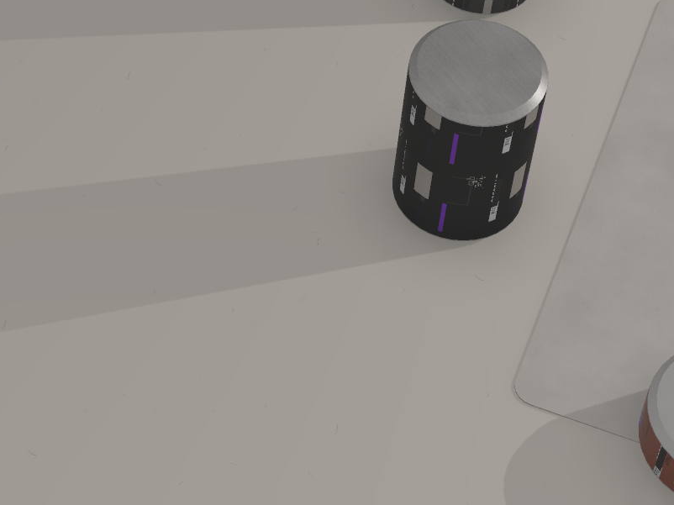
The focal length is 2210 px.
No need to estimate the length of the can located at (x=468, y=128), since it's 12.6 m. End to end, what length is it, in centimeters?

I think there's been a mix-up: it looks like 12.6 centimetres, not 12.6 m.

